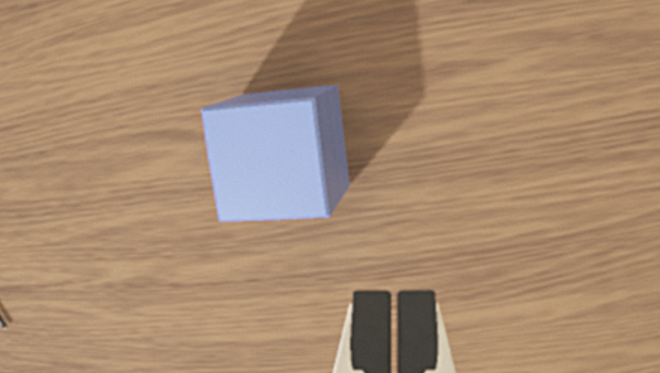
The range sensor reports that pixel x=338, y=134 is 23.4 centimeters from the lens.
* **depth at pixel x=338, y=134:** 23.4 centimeters
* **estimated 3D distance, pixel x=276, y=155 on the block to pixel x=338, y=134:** 3.6 centimeters
